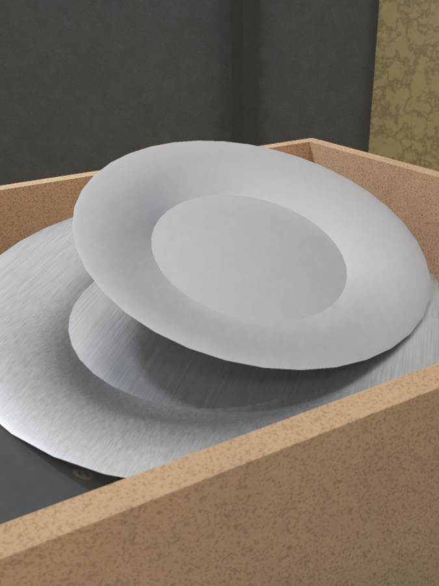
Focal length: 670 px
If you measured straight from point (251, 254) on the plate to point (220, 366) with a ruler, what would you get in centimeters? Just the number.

7.4

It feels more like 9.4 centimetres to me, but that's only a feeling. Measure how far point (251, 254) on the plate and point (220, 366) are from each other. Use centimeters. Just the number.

7.4

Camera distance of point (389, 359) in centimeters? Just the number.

29

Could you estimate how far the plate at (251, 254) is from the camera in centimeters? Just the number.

34.3

